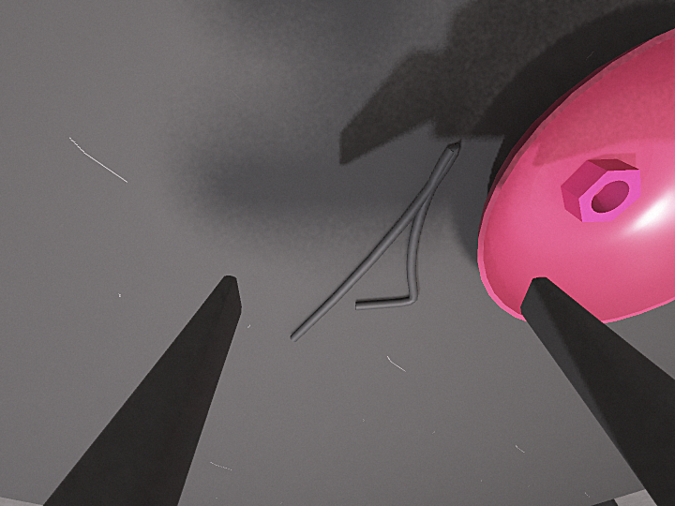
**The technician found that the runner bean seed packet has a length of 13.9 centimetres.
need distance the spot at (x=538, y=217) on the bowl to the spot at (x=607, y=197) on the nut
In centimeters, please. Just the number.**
3.8

